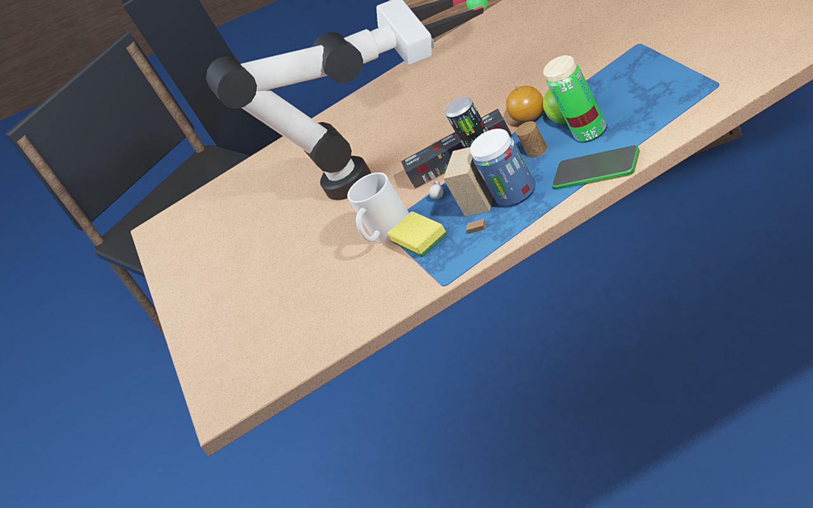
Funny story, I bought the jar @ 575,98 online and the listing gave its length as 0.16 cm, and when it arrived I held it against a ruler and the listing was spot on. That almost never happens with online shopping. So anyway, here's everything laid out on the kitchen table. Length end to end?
It looks closer to 0.16 metres, so I'd double-check that 0.16 cm.
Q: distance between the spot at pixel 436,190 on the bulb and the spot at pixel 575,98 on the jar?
0.3 metres
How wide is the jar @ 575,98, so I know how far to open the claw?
0.06 metres
